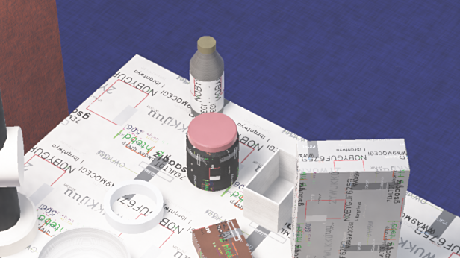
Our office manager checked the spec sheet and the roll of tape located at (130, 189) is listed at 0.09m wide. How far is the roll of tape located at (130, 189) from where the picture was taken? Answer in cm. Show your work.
Real size ≈ 9.0 cm (given)
Opposite edges: (104, 206), (163, 206)
Apparent size = 163 - 104 = 59 px
Focal length ≈ 1370 px
Distance = focal length · real size / apparent size = 1370 · 9.0 / 59 = 209.0 cm
